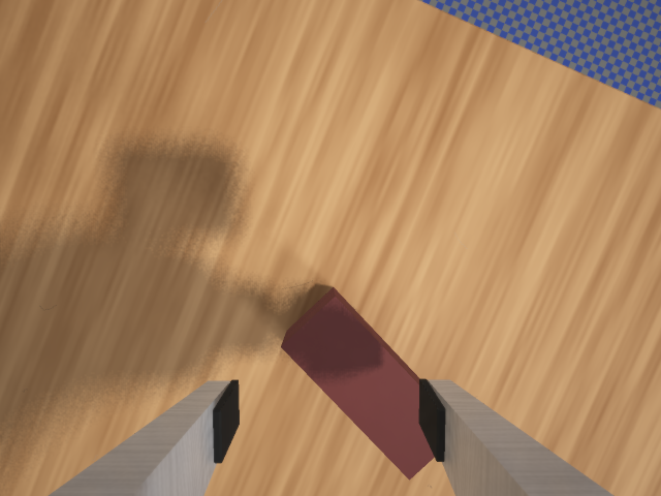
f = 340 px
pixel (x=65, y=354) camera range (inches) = 6.4
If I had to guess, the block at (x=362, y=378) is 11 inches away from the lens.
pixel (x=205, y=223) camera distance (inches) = 6.4
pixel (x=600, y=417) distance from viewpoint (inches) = 6.7
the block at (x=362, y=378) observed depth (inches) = 5.6
